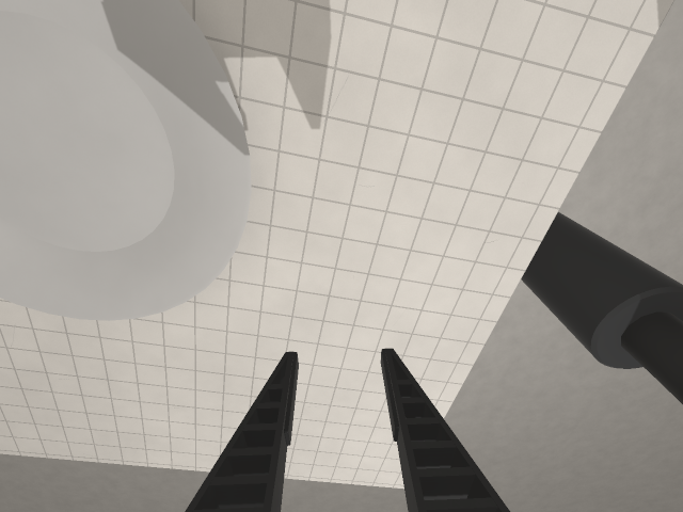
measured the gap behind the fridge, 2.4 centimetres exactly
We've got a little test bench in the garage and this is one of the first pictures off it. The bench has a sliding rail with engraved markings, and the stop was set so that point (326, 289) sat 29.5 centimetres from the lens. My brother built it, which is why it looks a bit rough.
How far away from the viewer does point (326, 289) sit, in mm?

295 millimetres

